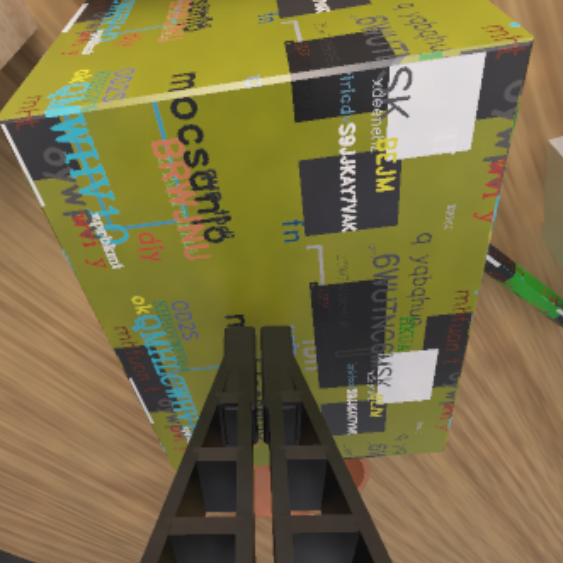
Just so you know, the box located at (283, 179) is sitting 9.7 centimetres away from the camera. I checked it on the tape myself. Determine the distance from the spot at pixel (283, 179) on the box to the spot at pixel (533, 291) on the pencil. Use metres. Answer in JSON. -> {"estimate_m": 0.167}
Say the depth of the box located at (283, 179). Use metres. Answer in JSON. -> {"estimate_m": 0.097}
